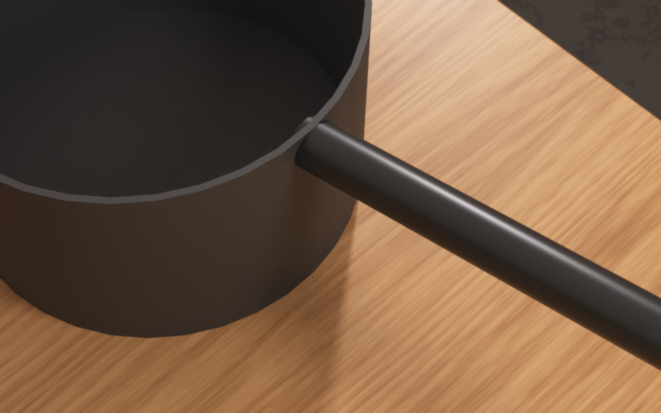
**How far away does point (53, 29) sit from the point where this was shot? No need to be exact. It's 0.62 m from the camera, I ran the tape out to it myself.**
0.62 m

